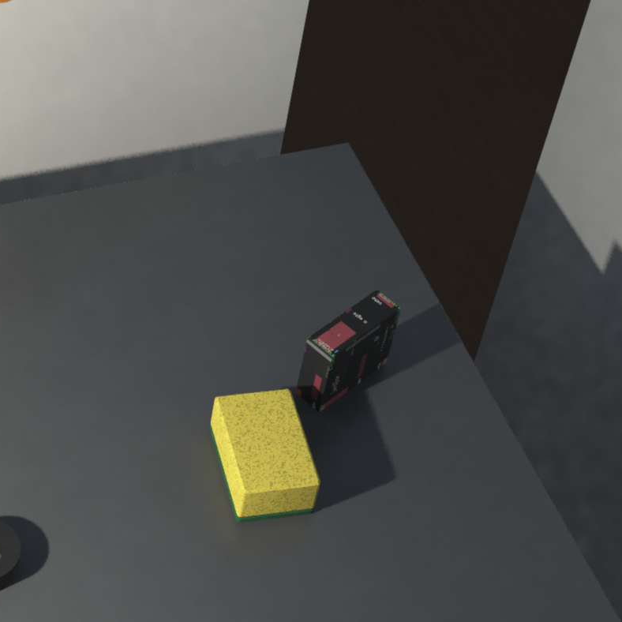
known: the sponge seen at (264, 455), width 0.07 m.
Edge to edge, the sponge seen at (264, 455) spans 0.07 m.
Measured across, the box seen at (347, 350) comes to 0.11 m.
